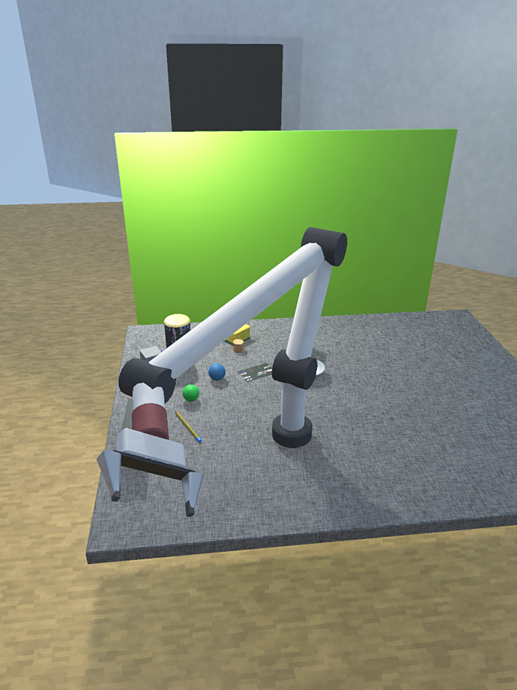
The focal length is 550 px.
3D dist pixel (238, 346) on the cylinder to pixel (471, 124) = 3115 mm
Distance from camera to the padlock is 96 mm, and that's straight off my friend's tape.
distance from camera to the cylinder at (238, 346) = 1481 mm
